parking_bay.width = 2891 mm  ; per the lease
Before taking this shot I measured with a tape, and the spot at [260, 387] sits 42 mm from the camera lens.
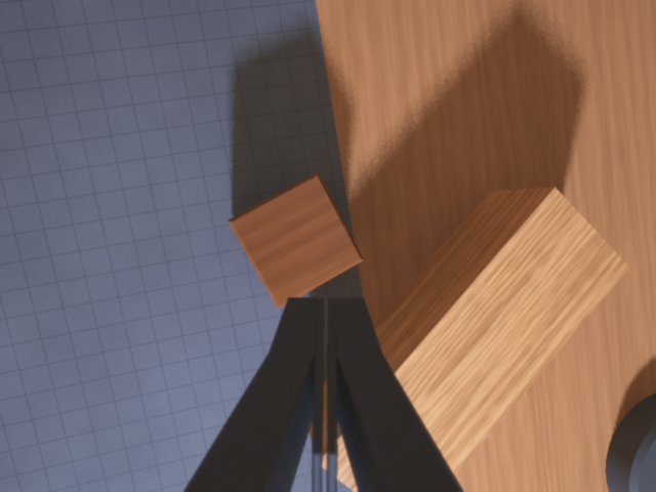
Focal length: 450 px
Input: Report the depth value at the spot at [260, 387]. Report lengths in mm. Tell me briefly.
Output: The spot at [260, 387] has a depth from the camera of 42 mm.
